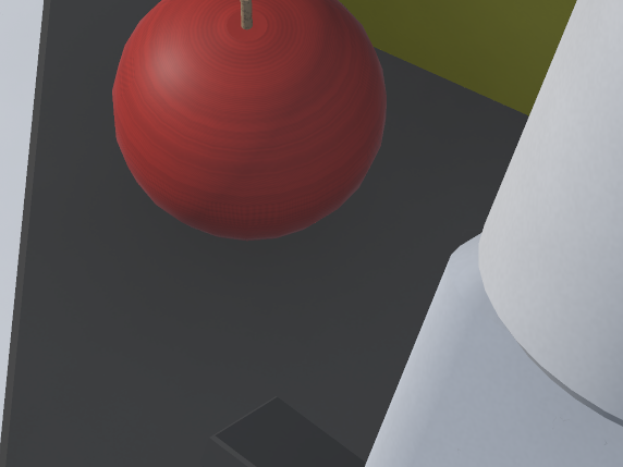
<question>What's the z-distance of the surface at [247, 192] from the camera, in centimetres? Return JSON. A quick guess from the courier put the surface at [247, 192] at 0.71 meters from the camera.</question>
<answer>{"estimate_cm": 65.4}</answer>
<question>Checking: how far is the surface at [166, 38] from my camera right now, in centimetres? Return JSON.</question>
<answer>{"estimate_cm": 65.8}</answer>
